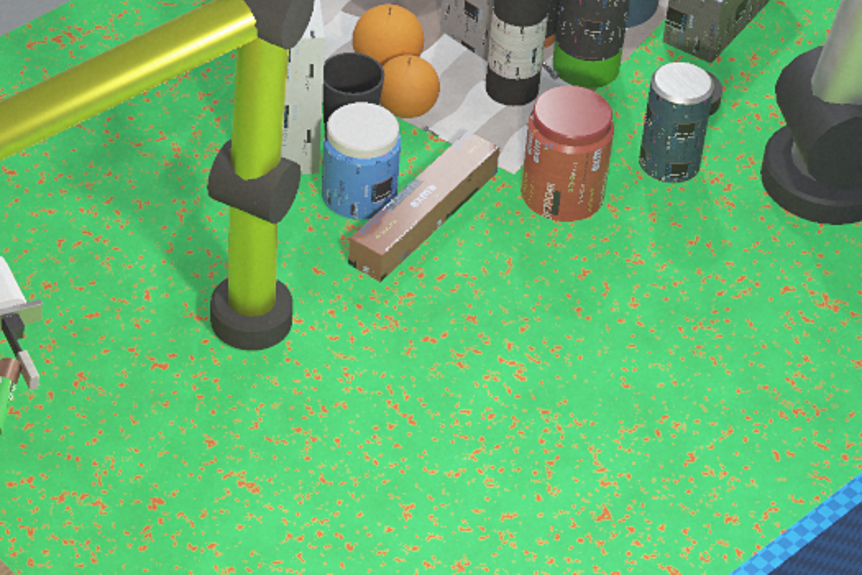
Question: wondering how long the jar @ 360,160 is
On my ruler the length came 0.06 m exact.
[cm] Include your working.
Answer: Physical size = 6.0 cm (given)
There's nothing to calculate: the length is 6.0 cm.
